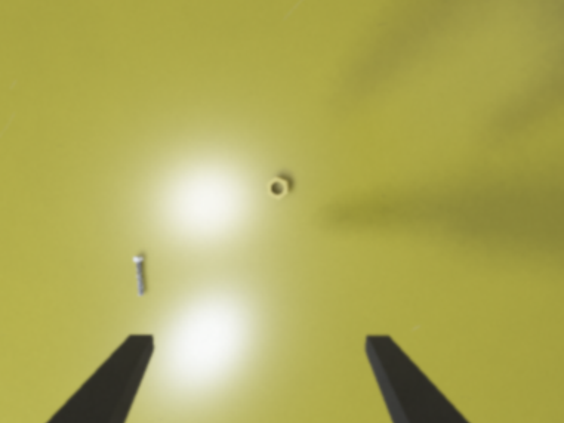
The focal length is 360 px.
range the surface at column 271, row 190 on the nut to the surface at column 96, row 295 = 133 millimeters.
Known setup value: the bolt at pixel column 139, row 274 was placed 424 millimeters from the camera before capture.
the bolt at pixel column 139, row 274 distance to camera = 424 millimeters.
